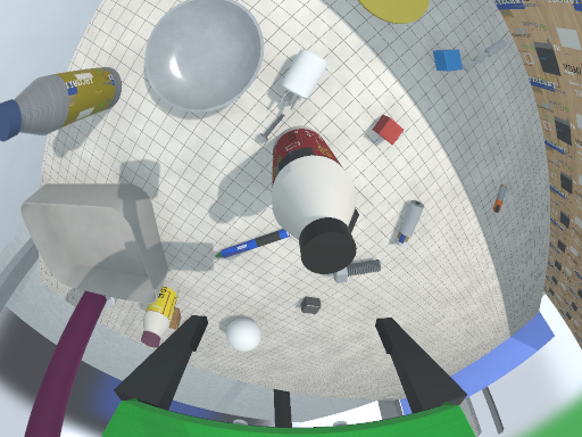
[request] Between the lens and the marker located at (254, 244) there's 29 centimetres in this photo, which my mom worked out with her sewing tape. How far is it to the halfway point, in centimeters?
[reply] 14.5 cm
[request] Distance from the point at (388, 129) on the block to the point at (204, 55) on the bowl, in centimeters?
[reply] 18.7 cm
